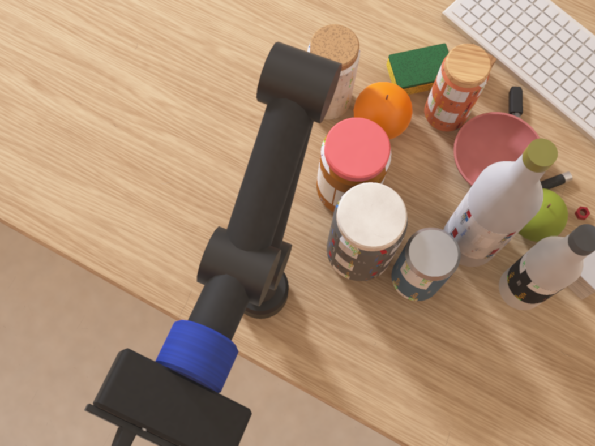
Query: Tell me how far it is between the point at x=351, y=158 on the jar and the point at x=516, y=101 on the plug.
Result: 12 inches
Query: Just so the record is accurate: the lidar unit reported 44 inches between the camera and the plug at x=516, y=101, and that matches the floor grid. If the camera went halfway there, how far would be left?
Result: That comes to 22 inches.
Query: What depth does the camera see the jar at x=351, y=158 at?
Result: 37 inches from the camera.
